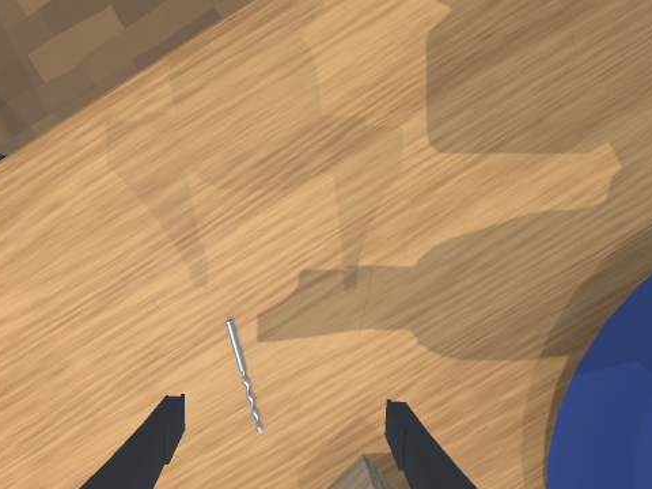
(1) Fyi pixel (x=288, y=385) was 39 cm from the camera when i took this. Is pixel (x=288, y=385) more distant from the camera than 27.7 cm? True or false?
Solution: true
